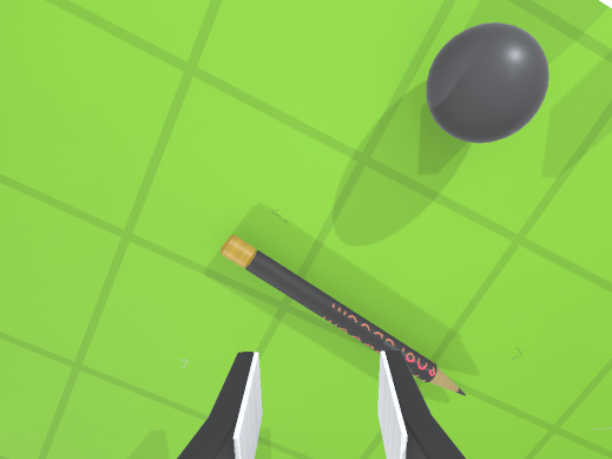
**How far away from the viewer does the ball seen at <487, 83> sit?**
89 mm.

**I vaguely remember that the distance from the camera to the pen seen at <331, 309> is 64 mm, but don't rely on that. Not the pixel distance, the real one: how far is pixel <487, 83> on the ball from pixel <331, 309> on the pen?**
81 mm.

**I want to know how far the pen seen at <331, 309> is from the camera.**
133 mm.

